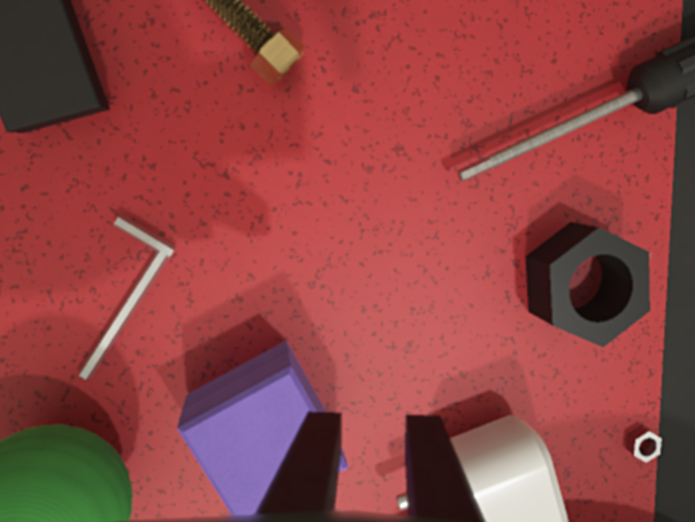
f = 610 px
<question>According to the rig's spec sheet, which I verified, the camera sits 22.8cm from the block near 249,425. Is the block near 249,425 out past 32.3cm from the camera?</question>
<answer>No</answer>
